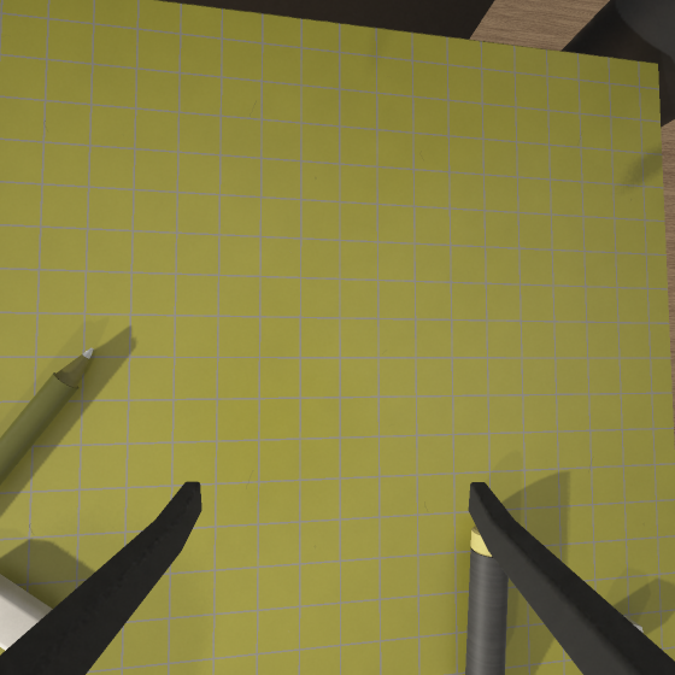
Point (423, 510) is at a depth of 21.8 centimetres.
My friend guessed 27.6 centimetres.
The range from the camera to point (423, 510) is 21.8 centimetres.
